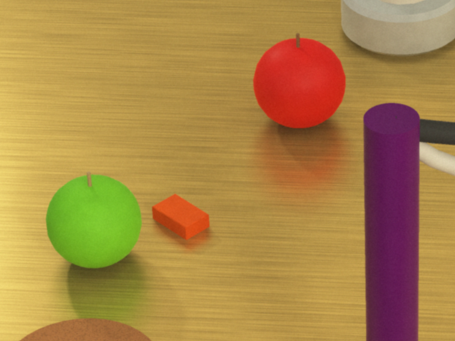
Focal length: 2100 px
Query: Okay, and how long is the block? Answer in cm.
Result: about 4 centimetres
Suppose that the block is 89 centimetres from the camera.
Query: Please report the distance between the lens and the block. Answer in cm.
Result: 89 centimetres
